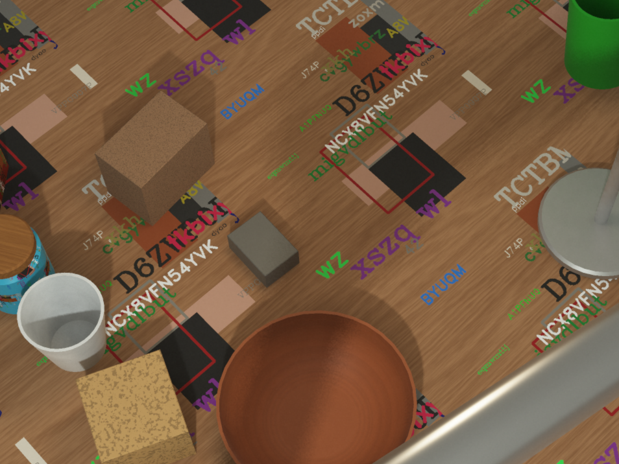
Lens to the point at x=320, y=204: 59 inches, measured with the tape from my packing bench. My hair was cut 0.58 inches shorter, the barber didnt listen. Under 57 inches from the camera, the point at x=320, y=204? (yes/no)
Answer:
No.
